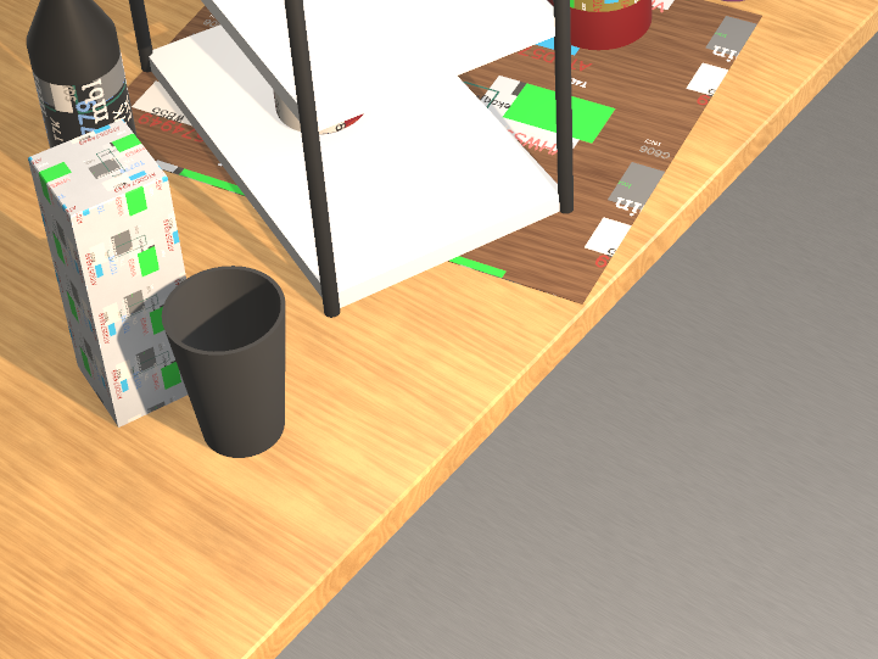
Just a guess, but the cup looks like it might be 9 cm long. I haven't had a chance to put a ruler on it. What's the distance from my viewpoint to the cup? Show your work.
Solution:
True size ≈ 12.7 cm
Edge pixels: (224, 267), (224, 454)
Apparent size = 454 - 267 = 187 px
Focal length ≈ 2130 px
Depth = focal length · true size / apparent size = 2130 · 12.7 / 187 = 144.7 cm
